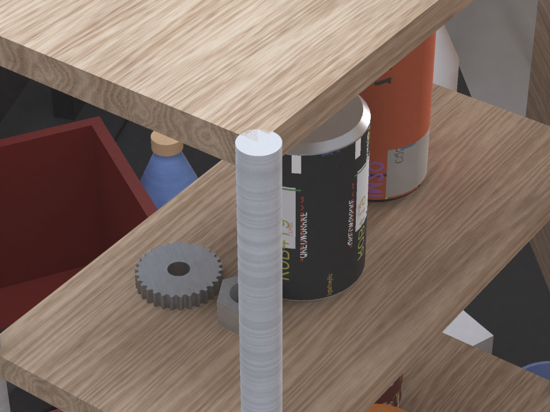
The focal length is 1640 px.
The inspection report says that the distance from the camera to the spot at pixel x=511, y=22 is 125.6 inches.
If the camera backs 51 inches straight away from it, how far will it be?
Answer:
176.6 inches
